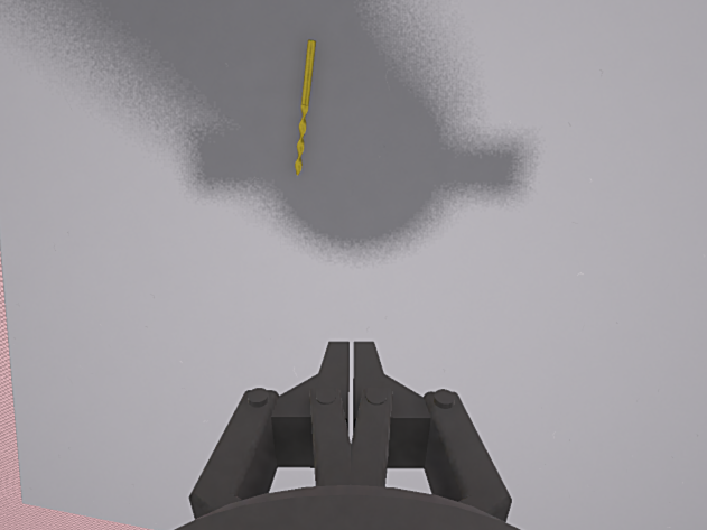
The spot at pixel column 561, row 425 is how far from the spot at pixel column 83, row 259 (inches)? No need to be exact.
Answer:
roughly 13 inches
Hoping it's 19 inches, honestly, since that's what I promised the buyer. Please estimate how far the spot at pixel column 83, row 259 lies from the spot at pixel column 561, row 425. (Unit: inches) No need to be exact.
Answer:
roughly 13 inches
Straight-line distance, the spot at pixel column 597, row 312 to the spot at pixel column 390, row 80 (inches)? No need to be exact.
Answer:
roughly 7 inches
